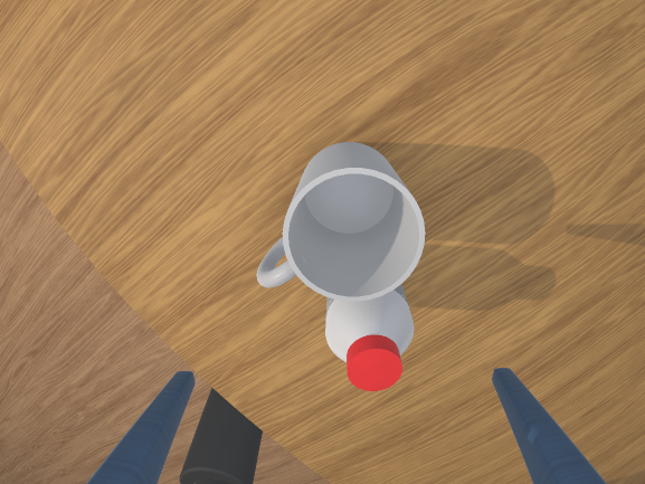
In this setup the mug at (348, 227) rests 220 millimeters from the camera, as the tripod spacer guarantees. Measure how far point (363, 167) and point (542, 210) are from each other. 139 millimeters.
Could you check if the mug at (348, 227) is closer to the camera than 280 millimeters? Yes.
